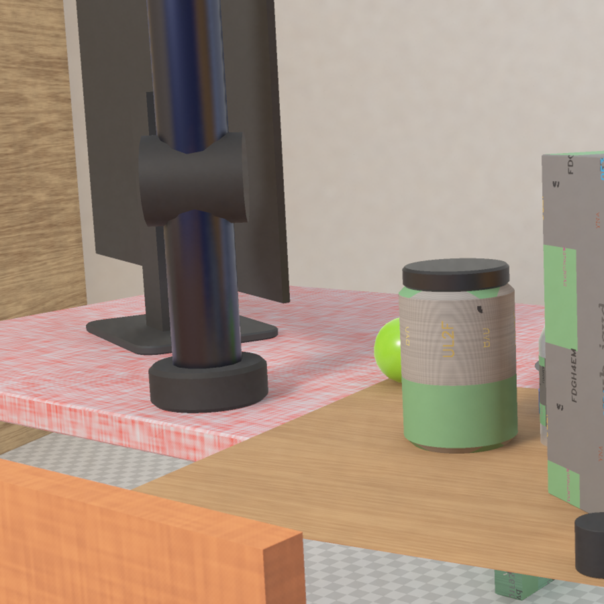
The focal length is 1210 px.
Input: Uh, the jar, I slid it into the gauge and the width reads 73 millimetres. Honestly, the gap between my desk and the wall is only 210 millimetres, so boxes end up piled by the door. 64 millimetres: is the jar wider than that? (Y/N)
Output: Y.
